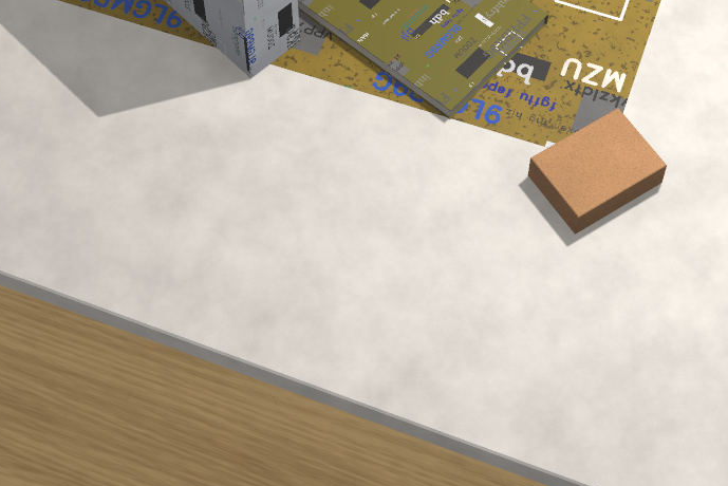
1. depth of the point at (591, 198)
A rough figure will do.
5ft.
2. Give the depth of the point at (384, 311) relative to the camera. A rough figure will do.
5ft.
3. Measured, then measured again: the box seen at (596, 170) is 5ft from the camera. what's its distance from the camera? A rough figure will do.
5ft.
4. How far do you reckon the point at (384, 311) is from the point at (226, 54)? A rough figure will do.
1ft.
